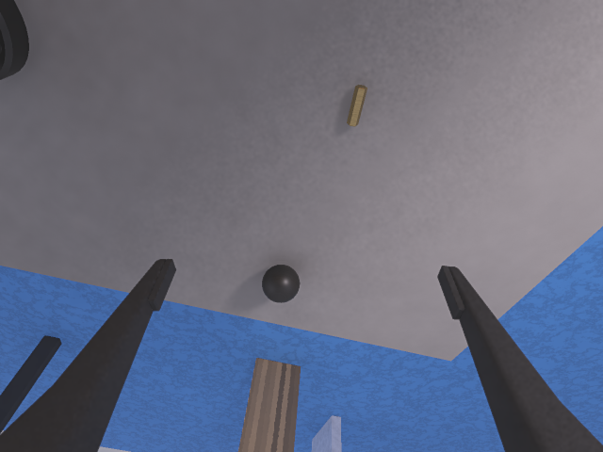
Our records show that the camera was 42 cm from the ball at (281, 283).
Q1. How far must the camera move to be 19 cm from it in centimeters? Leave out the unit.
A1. 23

